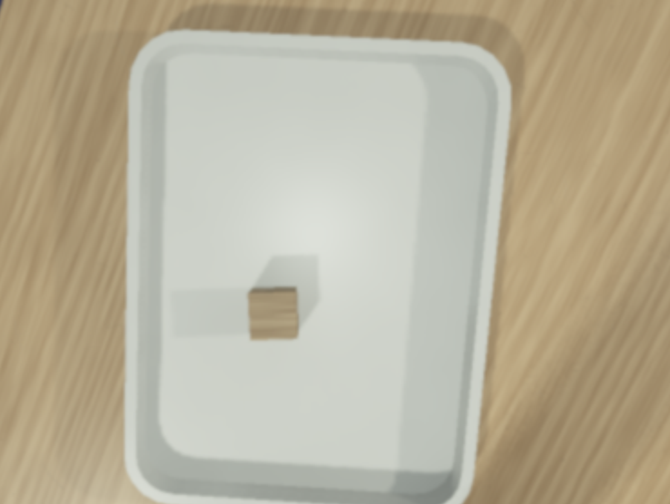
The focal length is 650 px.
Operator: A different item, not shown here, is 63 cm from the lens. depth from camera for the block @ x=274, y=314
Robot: 34.7 cm
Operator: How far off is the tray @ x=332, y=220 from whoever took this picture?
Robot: 37.1 cm
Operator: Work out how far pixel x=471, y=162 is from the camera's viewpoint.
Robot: 37.2 cm
